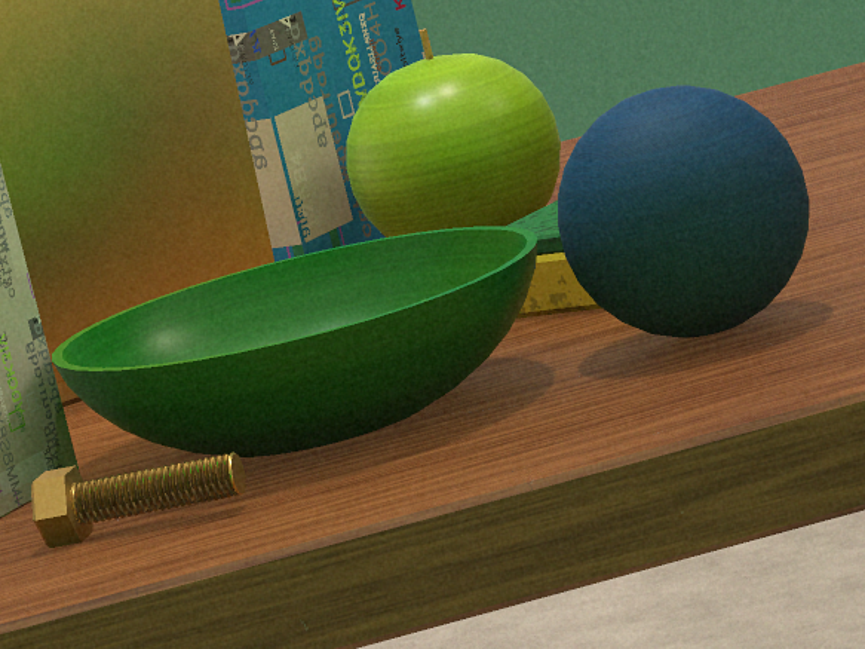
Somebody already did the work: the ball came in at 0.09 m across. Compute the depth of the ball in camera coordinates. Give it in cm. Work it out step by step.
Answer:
True size: about 9.0 cm (from the question)
Edges: (558, 211), (807, 211)
Size in pixels = 807 - 558 = 249 px
Focal length: about 4580 px
Distance = focal length * true size / size in pixels = 4580 * 9.0 / 249 = 165.5 cm
